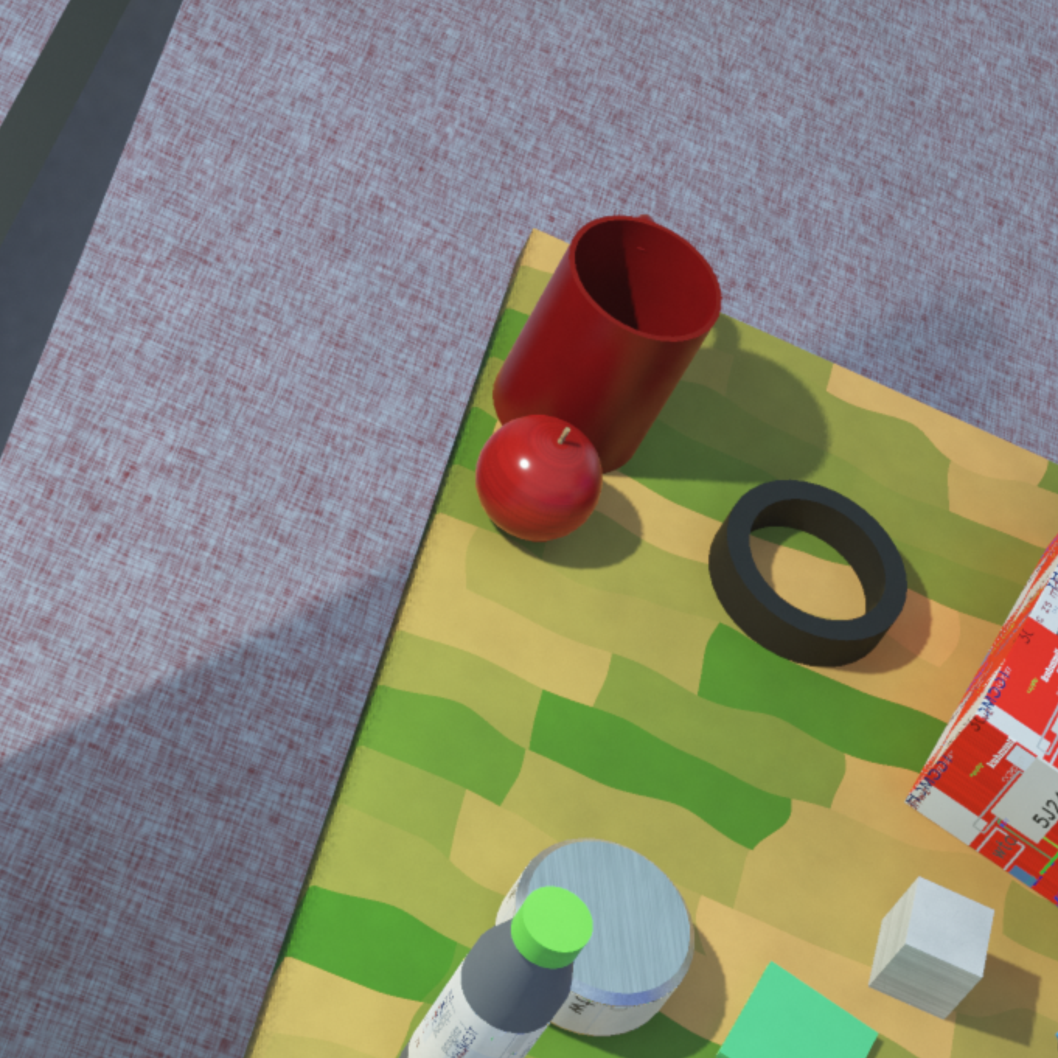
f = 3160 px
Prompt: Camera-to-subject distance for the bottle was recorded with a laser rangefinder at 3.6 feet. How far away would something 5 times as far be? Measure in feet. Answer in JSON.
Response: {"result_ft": 18}

